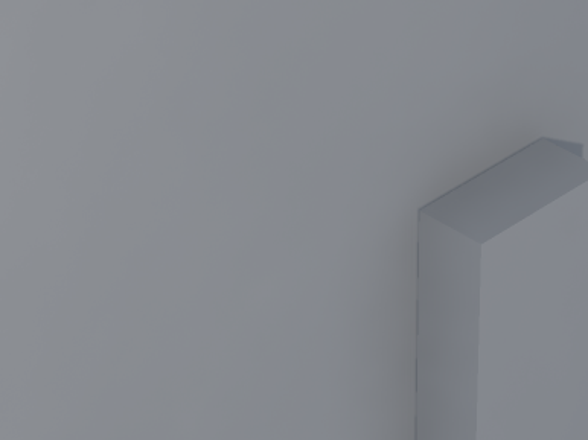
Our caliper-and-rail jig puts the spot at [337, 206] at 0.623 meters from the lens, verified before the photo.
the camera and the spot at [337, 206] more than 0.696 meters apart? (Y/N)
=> N
